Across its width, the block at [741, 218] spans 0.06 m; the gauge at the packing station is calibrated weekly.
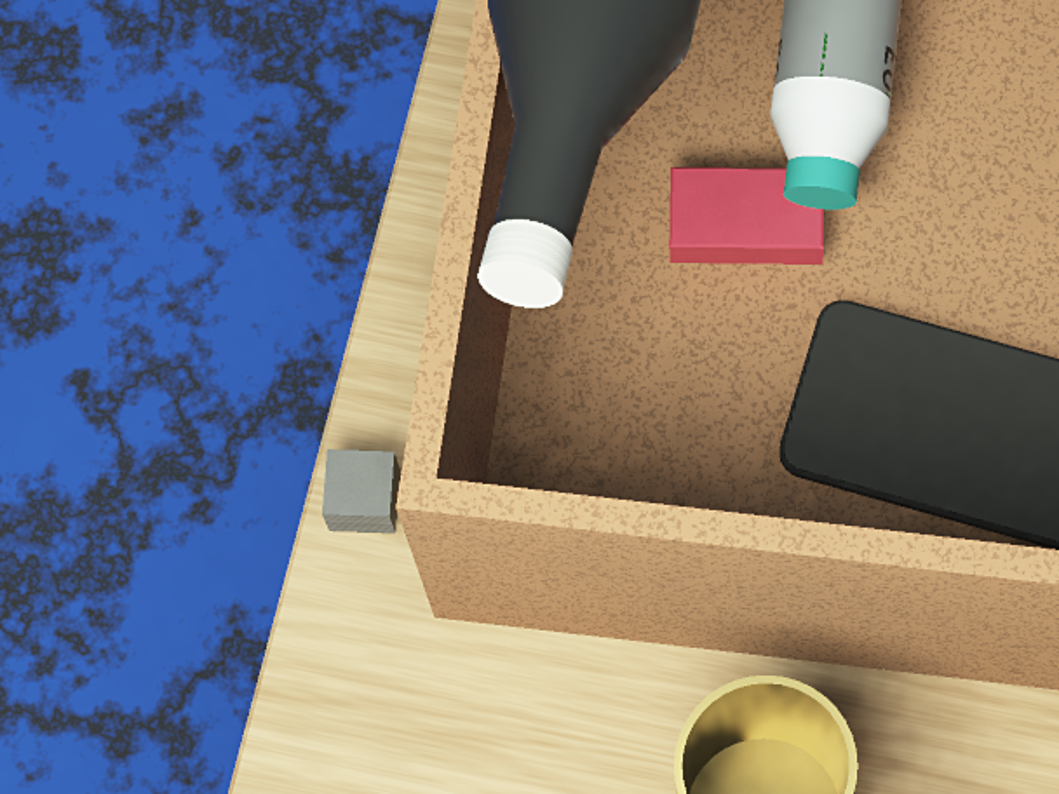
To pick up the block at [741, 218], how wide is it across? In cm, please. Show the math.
True span = 6.0 cm (as stated)
So the width is 6.0 cm.
